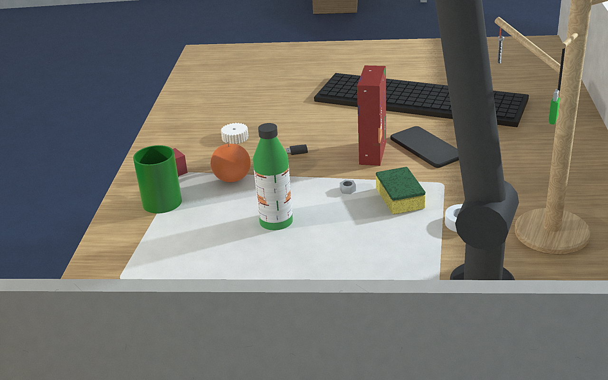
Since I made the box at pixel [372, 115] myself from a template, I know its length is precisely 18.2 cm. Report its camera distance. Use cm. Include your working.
Real size = 18.2 cm (given)
Edges: (371, 65), (371, 165)
Size in pixels = 165 - 65 = 100 px
Focal length ≈ 800 px
Distance = focal length * real size / size in pixels = 800 * 18.2 / 100 = 145.6 cm
